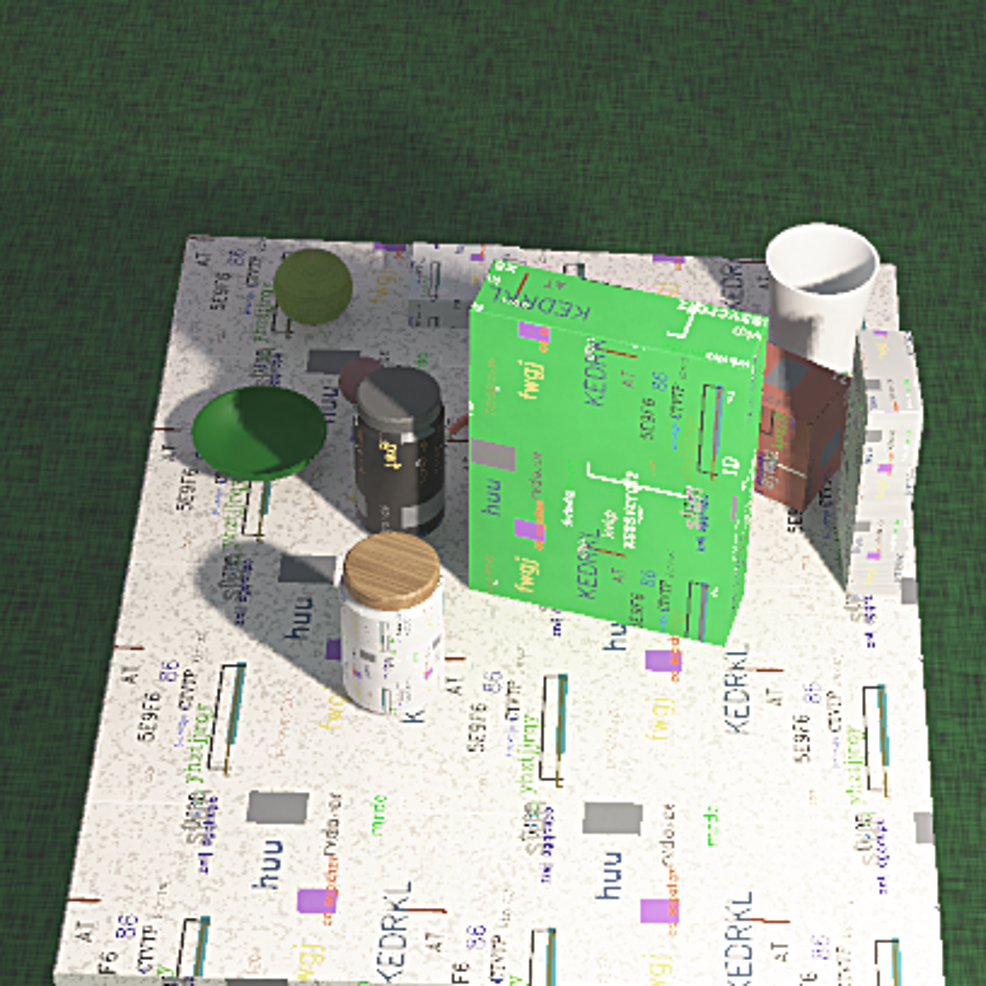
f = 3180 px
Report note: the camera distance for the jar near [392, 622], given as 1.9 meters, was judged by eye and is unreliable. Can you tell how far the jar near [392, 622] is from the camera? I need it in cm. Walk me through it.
Real span ~ 7.1 cm
Edges: (341, 622), (443, 622)
Span in pixels = 443 - 341 = 102 px
Depth = focal length * real span / span in pixels = 3180 * 7.1 / 102 = 221.4 cm
